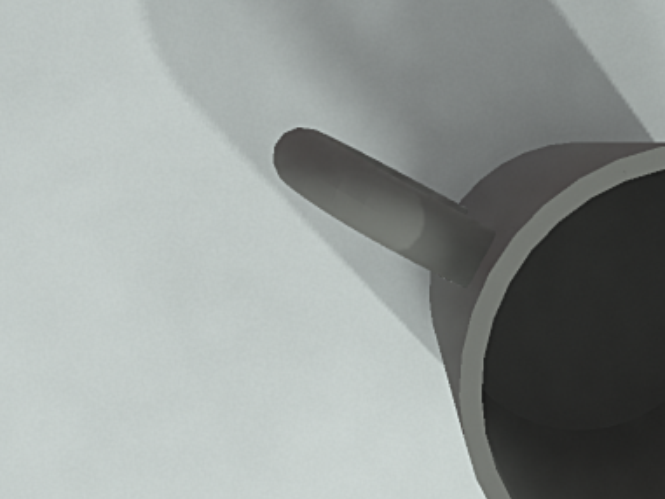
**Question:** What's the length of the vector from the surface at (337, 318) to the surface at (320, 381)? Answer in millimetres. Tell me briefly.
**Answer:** approx 15 millimetres

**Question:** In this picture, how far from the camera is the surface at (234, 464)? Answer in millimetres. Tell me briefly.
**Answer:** It's roughly 227 millimetres from the lens.

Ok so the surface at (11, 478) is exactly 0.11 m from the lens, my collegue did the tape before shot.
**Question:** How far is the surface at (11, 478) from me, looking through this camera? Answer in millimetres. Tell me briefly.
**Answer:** 110 millimetres, going by the figure you gave.

